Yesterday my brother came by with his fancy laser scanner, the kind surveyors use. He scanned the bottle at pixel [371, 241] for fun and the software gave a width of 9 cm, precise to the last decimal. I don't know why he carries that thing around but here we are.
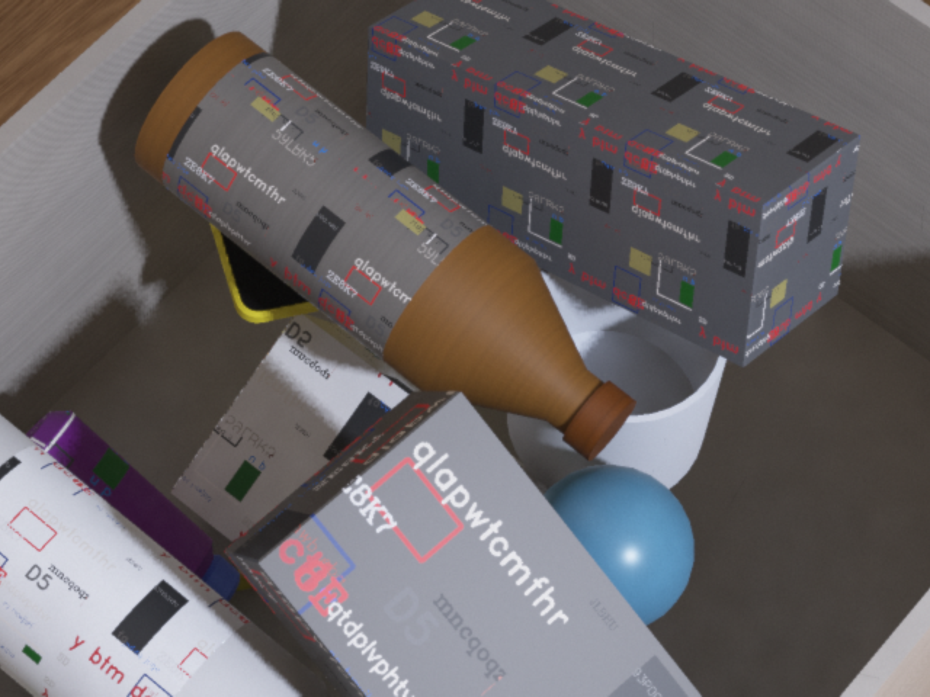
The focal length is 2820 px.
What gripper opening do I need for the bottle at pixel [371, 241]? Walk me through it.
True size = 9.0 cm (your figure)
No estimate is needed, so the answer is 9.0 cm.
